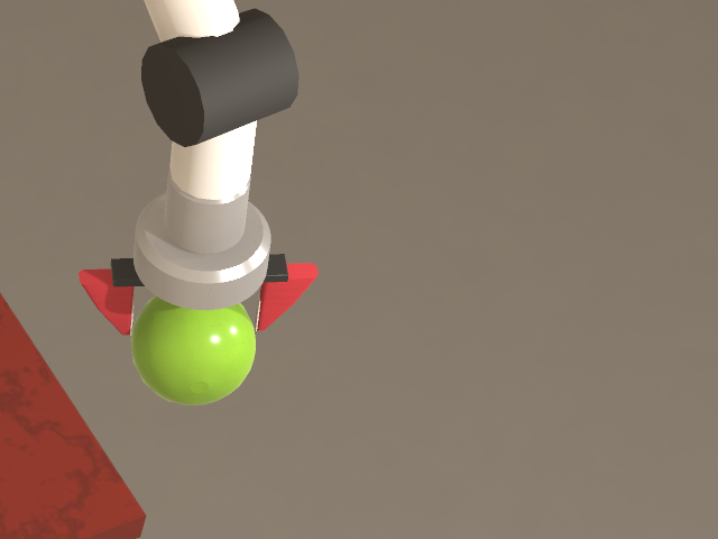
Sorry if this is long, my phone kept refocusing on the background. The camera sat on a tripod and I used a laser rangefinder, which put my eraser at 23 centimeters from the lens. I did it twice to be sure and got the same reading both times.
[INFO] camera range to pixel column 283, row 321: 316 centimeters
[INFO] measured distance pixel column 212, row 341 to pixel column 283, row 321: 149 centimeters
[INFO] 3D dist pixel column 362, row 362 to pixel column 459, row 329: 13 centimeters
